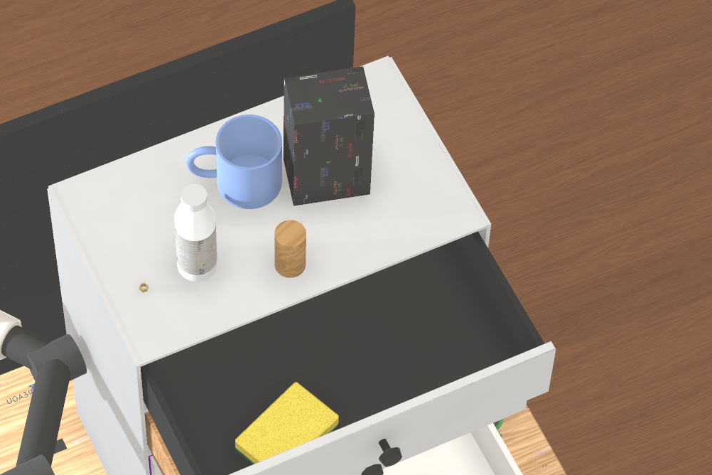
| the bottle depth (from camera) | 312 cm |
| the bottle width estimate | 5 cm |
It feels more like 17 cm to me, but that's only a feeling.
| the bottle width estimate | 5 cm |
